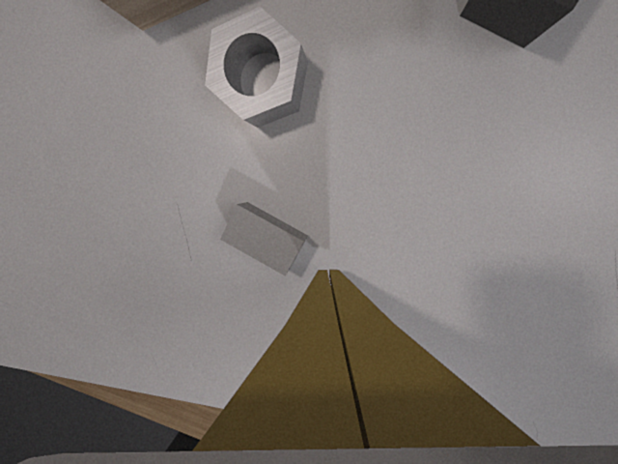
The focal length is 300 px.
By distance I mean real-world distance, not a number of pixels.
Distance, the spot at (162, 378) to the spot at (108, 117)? approx. 15.2 cm
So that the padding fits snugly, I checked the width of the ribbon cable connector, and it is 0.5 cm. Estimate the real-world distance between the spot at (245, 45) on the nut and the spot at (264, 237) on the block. approx. 8.6 cm
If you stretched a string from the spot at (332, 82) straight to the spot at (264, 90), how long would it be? approx. 3.3 cm
